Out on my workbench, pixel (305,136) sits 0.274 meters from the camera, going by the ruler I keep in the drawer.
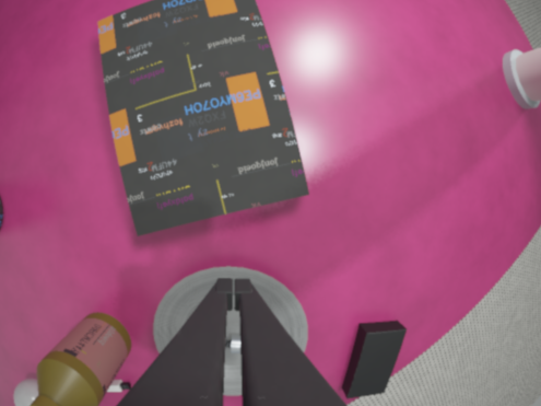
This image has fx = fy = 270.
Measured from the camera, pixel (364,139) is 0.281 meters away.
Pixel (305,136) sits 0.274 meters from the camera.
